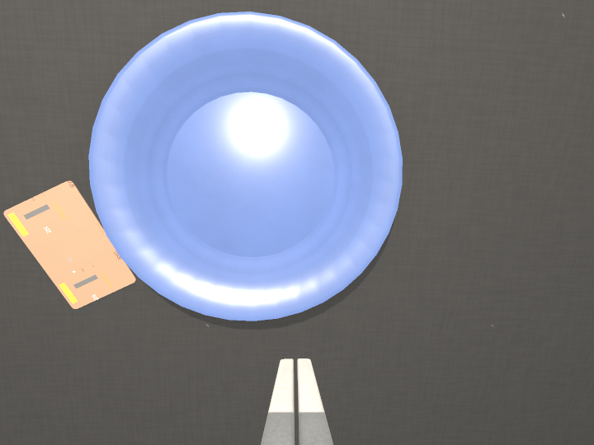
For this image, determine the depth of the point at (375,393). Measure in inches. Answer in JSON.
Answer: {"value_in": 13.3}
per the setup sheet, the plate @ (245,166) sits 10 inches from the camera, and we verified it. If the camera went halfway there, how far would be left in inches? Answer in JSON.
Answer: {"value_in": 5}
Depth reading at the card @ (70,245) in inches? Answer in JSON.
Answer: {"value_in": 10.3}
